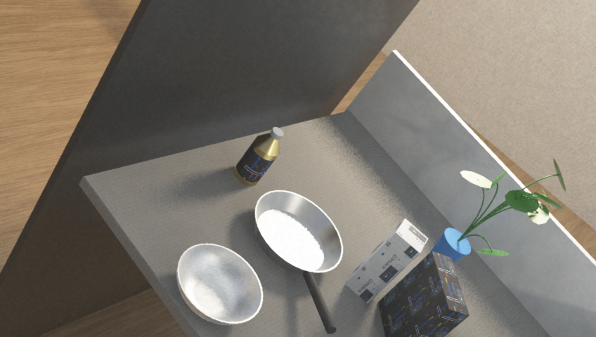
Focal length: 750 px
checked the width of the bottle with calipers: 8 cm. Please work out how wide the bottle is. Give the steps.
True size = 8.0 cm, as given
No estimate is needed, so the answer is 8.0 cm.
